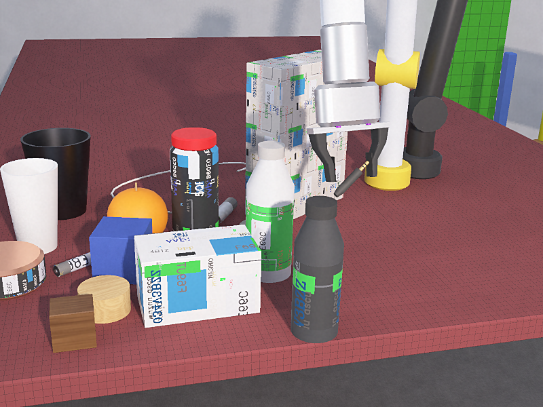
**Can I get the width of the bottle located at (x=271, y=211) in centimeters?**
Maybe 5.3 centimeters.

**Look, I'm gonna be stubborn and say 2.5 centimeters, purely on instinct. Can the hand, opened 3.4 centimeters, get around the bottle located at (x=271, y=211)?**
No

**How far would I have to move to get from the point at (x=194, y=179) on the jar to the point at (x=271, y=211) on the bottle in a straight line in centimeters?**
Just about 13.3 centimeters.

